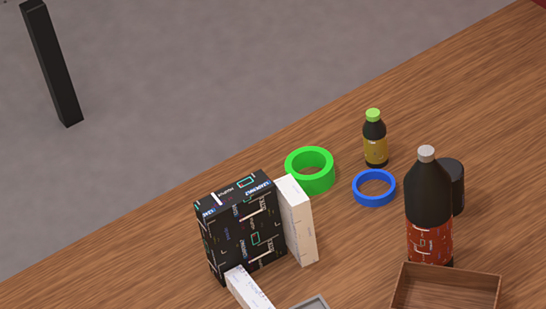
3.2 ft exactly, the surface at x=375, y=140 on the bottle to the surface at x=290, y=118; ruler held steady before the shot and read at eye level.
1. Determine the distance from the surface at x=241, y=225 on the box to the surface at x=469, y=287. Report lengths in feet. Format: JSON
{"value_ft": 1.1}
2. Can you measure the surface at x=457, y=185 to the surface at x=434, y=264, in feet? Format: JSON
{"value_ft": 0.4}
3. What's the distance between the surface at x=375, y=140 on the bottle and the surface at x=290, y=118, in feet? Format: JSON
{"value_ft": 3.2}
